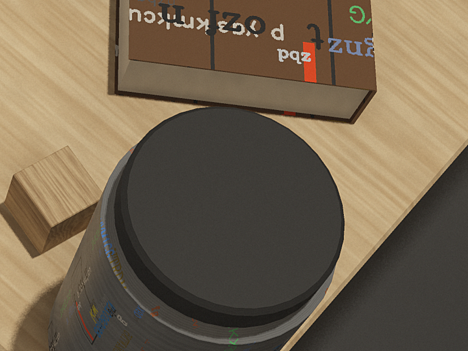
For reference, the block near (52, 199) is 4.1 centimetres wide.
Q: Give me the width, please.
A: 4.1 centimetres
